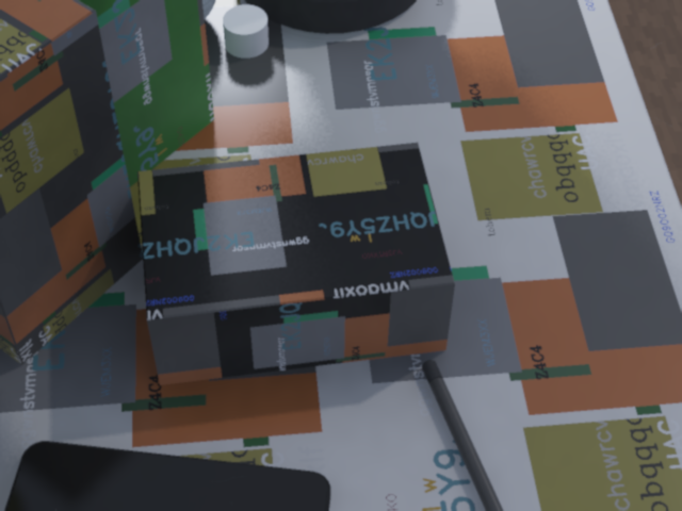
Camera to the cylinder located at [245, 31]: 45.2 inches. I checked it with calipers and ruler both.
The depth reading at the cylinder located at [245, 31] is 45.2 inches.
